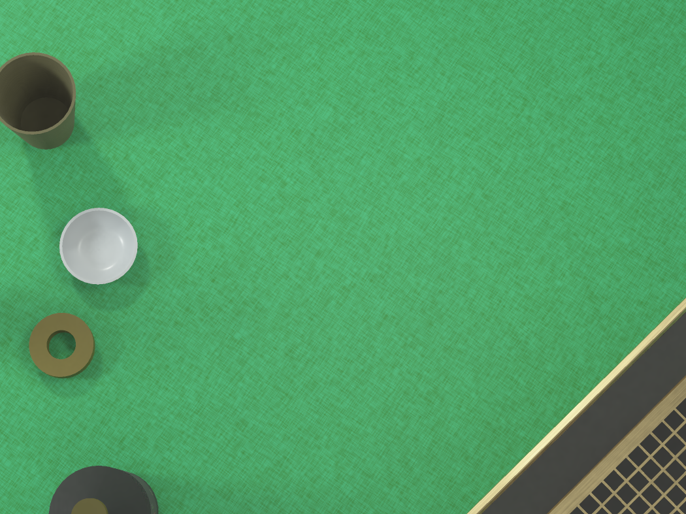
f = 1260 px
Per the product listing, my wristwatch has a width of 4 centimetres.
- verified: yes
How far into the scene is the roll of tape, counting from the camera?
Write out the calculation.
Actual size ≈ 7.3 cm
Endpoints: (38, 322), (85, 368)
Size in the image = √((85 - 38)² + (368 - 322)²) = 66 px
Distance from the camera = focal length · actual size / size in the image = 1260 · 7.3 / 66 = 139.4 cm
